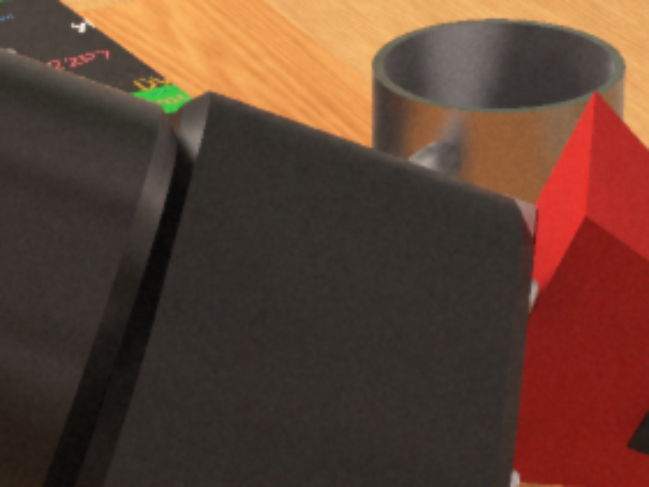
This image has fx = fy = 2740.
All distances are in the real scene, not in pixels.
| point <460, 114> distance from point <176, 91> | 8 in. |
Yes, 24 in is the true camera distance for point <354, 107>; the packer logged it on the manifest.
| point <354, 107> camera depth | 24 in. |
